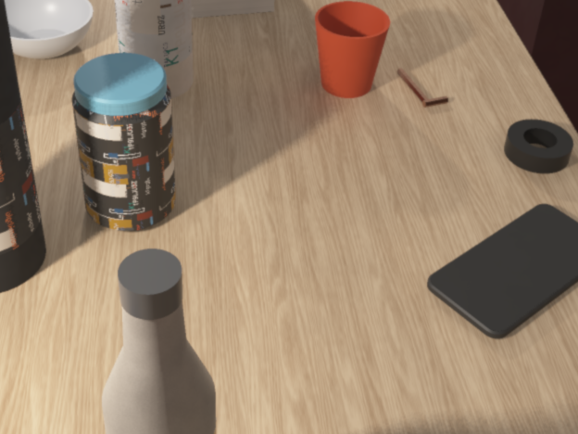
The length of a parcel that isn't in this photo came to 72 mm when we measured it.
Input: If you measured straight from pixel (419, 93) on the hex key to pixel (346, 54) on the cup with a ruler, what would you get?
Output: About 97 mm, straight-line.
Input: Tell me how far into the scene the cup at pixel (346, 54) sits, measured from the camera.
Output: Somewhere near 897 mm.
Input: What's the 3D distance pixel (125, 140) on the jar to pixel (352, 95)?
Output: Estimated: 312 mm.
